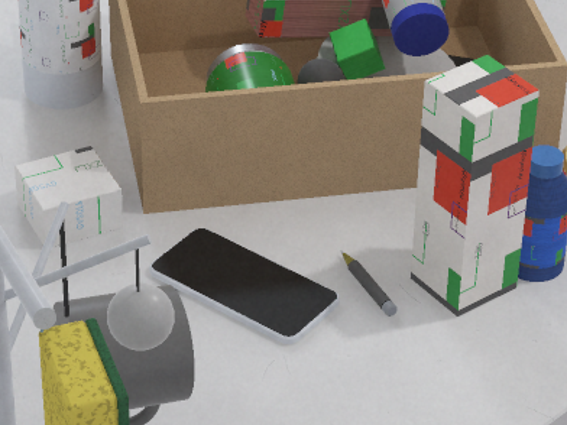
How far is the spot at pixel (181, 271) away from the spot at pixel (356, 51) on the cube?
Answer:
0.29 m
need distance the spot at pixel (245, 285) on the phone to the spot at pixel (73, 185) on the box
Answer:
0.18 m
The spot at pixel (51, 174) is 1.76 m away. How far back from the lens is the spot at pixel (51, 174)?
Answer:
1.76 m
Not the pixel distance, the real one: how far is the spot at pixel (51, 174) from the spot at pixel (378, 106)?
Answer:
0.29 m
